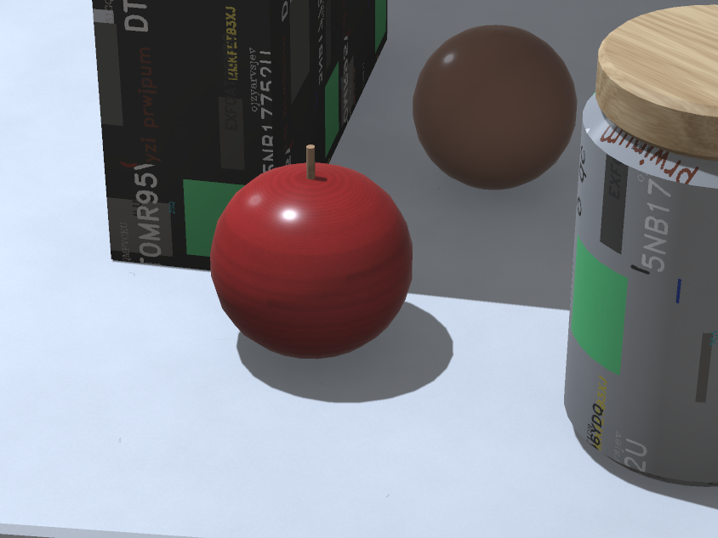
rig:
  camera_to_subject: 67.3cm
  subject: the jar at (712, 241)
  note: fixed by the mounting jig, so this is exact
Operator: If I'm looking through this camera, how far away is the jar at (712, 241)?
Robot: 67.3cm
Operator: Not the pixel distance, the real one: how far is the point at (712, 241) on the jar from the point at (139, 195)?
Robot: ~28.5cm
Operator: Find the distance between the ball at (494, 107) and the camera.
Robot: ~88.7cm
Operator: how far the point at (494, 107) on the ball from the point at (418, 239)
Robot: ~6.8cm
